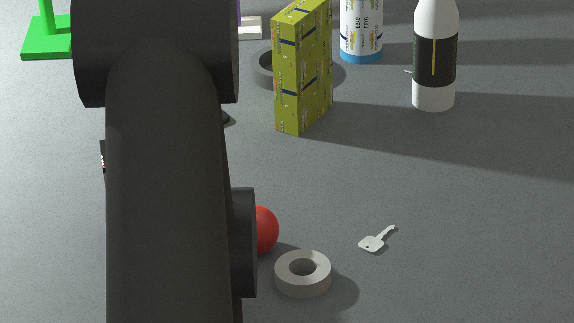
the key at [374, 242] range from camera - 1.4m
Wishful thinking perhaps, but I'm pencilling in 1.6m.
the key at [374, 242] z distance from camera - 1.4m
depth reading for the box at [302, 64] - 1.5m
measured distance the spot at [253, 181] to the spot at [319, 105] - 0.2m
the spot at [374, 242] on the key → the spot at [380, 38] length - 0.5m
